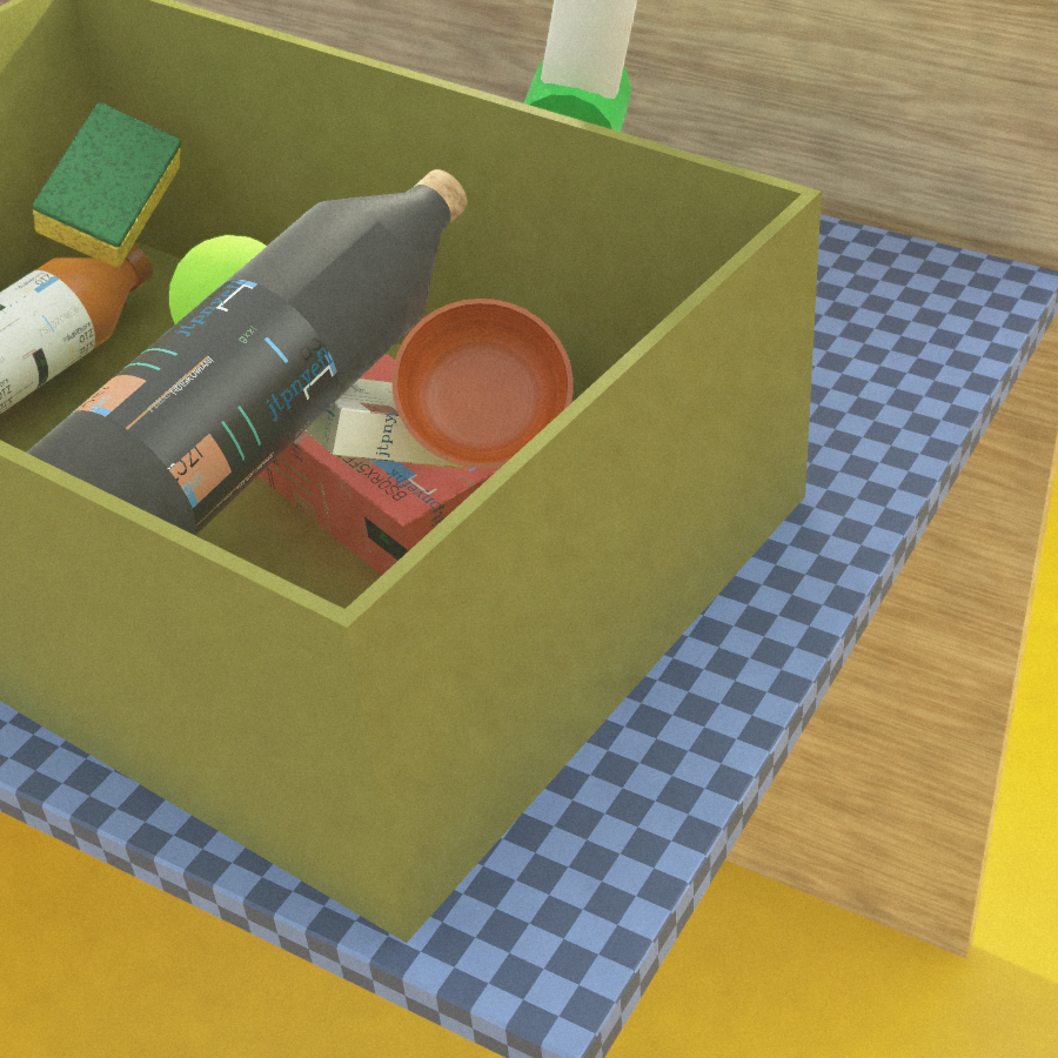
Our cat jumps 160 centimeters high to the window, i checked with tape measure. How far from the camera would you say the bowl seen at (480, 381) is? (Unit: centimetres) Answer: About 98 centimeters from the camera.
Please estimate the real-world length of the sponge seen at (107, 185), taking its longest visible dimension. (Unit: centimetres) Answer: Probably 10.2 centimeters.
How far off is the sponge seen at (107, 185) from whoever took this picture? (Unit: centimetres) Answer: About 116.9 centimeters from the camera.
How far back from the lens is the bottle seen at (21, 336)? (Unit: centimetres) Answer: Somewhere near 111.6 centimeters.
